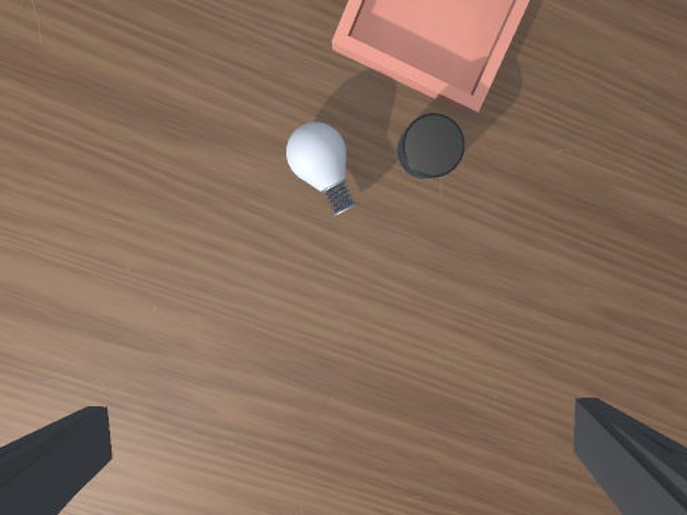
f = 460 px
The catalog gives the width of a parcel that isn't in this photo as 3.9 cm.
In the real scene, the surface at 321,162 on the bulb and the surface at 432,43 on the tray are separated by 10.5 cm, point to point.
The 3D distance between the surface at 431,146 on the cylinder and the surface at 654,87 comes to 15.8 cm.
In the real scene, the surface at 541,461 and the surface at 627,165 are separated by 21.4 cm, point to point.
